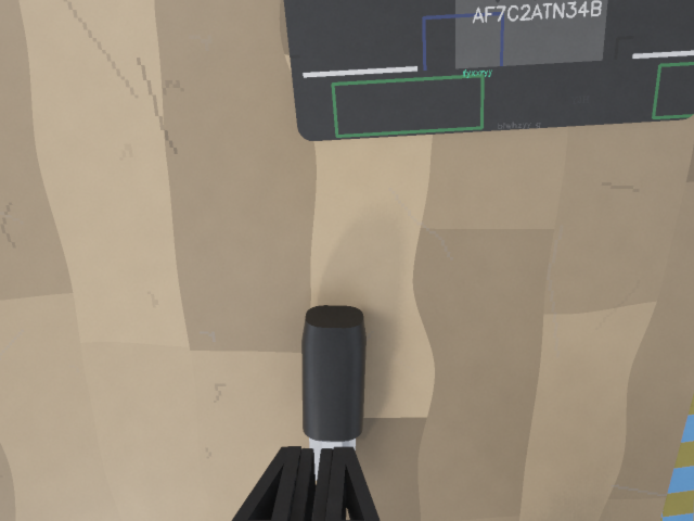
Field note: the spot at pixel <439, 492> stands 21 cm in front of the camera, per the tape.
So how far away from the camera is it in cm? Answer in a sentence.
Seen from the camera, the spot at pixel <439, 492> lies at a depth of 21 cm.
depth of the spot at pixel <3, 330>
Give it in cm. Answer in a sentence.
Along the camera's viewing axis, the spot at pixel <3, 330> is 18.7 cm out.
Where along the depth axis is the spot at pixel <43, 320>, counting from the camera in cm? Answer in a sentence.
The camera sees the spot at pixel <43, 320> at a depth of 18.5 cm.
